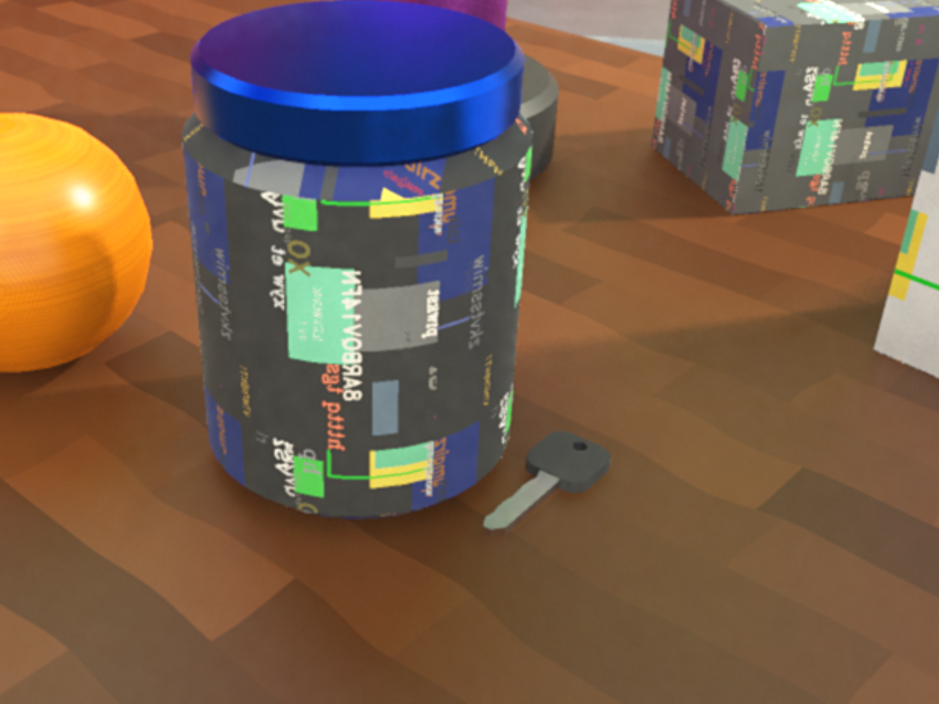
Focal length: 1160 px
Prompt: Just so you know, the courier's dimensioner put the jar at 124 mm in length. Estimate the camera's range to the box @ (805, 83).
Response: 413 mm from the camera.

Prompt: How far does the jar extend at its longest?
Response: It's 124 mm.

